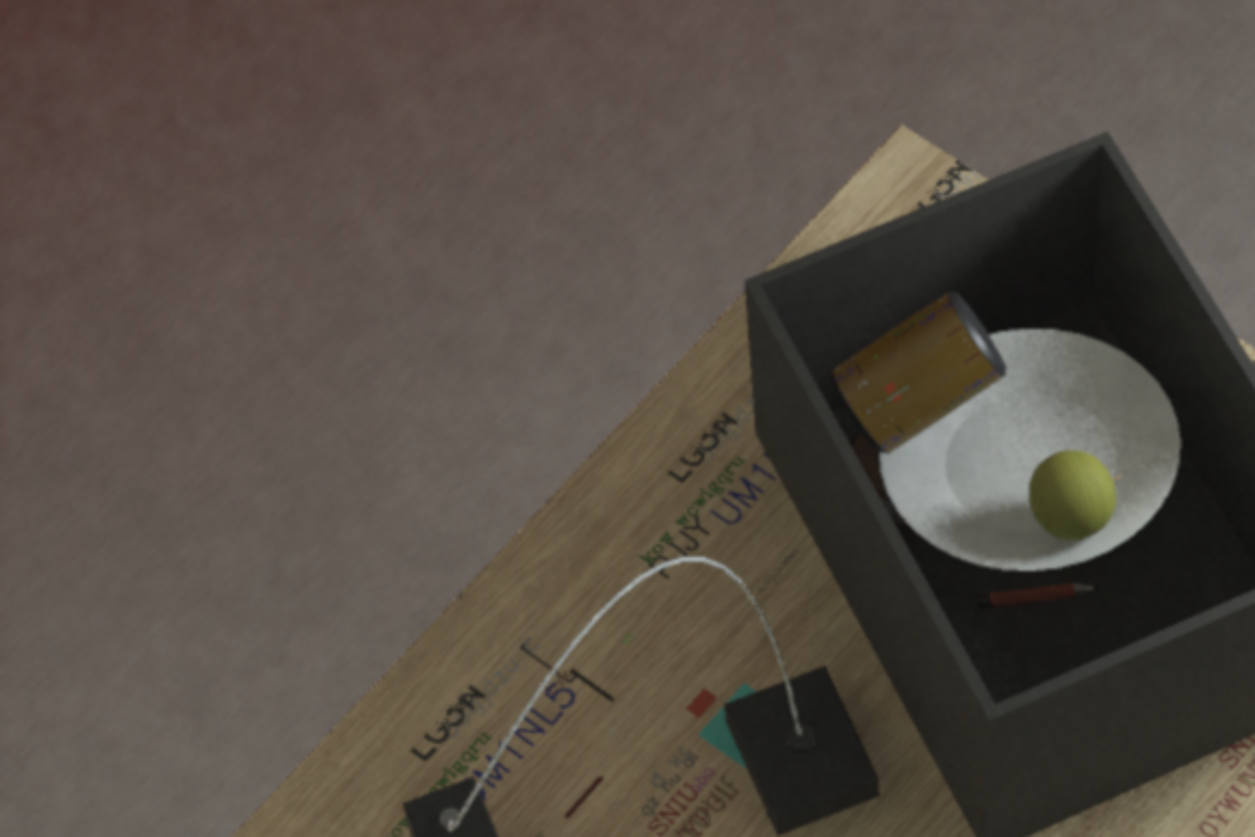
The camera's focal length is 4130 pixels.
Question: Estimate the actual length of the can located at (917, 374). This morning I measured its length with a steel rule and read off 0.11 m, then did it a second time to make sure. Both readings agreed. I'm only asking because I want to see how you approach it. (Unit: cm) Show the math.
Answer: Physical span ≈ 11.0 cm (given)
Answer: 11.0 cm
